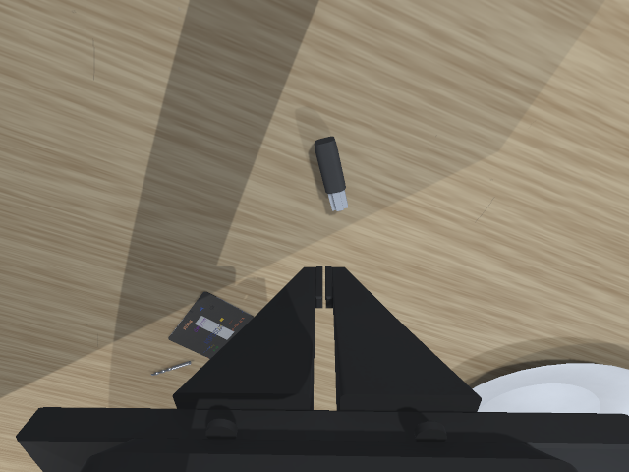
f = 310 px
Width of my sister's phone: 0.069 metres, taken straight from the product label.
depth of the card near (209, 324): 0.309 metres
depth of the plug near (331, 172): 0.206 metres
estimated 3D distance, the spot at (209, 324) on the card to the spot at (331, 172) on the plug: 0.201 metres
